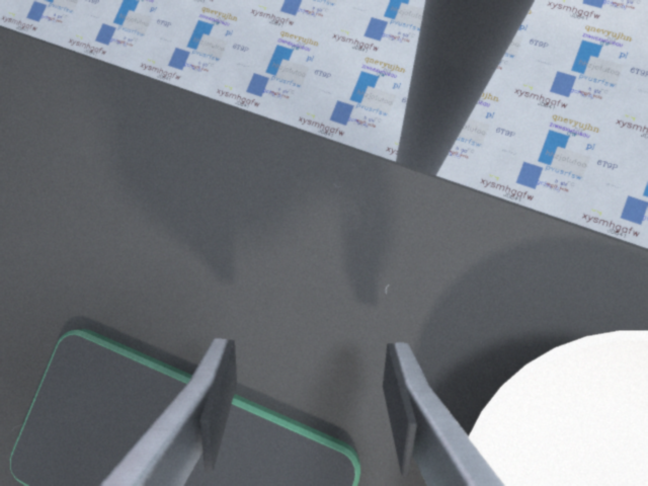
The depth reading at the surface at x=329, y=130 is 1.128 meters.
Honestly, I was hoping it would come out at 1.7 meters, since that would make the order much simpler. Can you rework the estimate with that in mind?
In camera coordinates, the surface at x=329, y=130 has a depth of 1.128 meters.
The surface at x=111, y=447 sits 0.179 meters from the camera.
